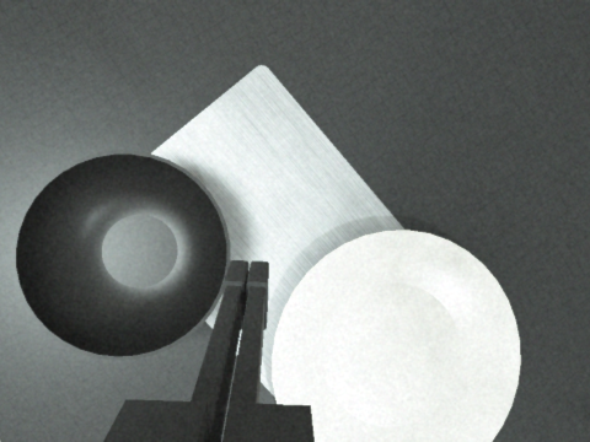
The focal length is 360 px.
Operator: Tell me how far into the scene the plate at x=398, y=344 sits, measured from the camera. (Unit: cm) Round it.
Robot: about 36 cm
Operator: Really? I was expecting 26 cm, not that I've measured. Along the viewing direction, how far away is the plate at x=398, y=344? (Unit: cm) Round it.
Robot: about 36 cm
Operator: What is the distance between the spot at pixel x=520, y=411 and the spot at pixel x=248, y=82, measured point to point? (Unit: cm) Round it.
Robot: about 43 cm
